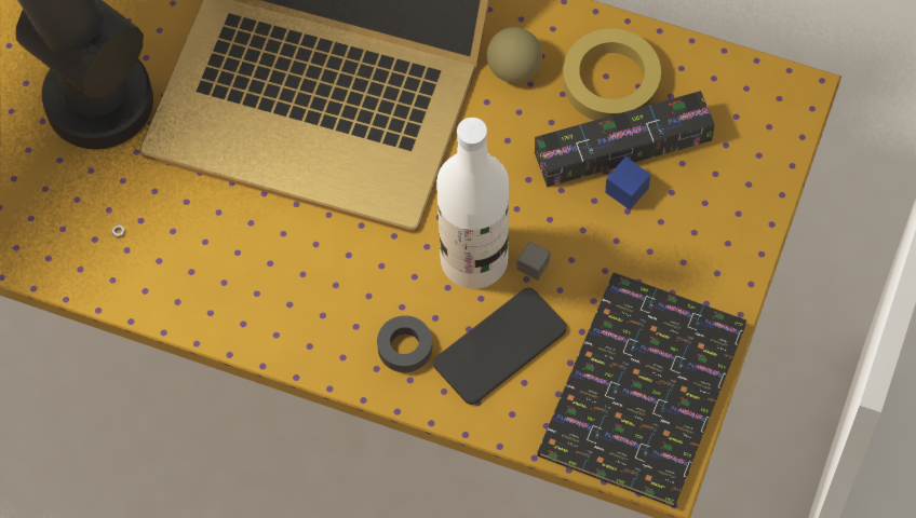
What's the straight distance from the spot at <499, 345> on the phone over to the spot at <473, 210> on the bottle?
About 20 cm.
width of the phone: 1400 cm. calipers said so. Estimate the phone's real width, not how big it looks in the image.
I think there's been a mix-up: it looks like 7 cm, not 1400 cm.
